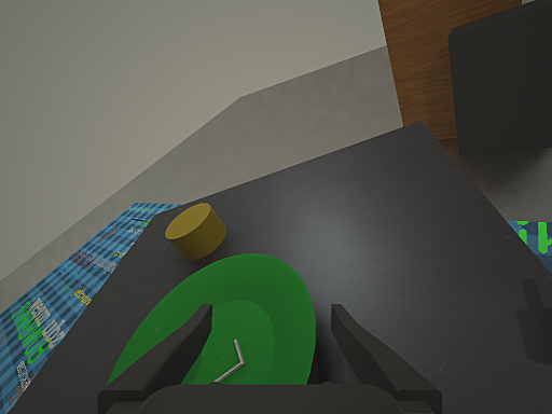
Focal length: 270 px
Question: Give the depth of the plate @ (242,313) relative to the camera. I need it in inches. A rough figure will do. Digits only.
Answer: 8

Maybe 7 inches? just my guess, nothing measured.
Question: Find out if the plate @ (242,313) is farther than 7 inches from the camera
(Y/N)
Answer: Y

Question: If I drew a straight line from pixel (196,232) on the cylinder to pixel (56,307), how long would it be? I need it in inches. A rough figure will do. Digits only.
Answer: 10

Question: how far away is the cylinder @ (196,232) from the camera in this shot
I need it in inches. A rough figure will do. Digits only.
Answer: 11

